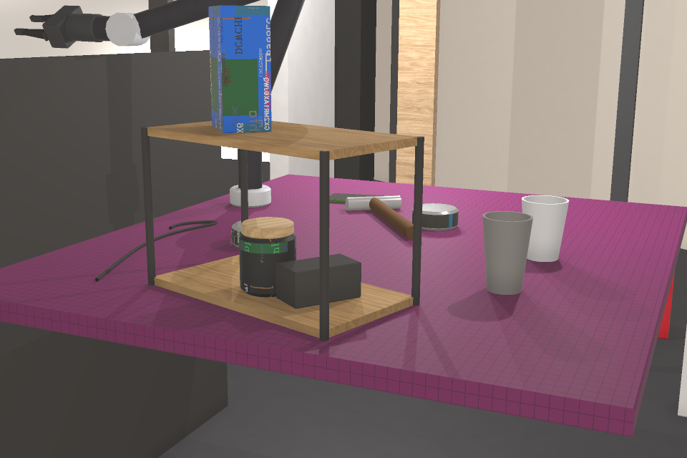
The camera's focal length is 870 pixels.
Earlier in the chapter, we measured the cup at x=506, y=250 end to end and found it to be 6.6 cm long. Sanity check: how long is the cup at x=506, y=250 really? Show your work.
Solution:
True span = 6.6 cm, as given
There's nothing to calculate: the length is 6.6 cm.
